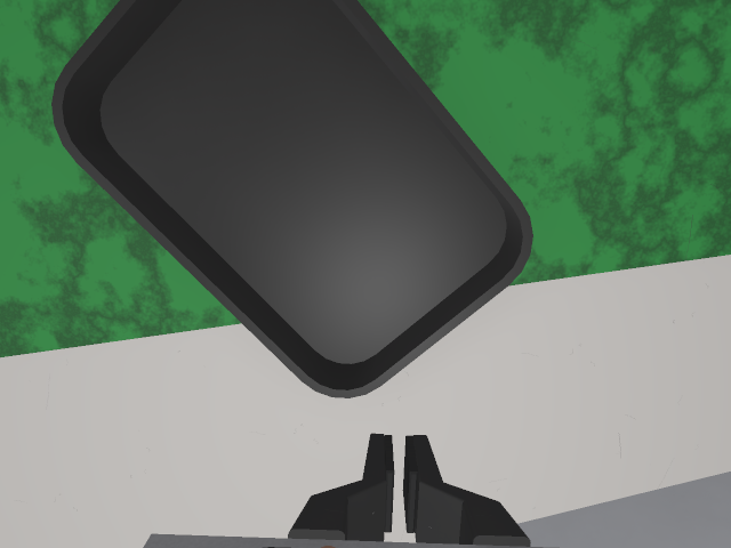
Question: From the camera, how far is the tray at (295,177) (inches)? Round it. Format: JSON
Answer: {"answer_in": 10}

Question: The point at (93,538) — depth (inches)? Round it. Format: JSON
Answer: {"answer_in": 14}

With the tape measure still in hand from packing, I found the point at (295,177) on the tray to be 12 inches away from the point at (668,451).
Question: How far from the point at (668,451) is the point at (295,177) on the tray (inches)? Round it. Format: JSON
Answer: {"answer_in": 12}

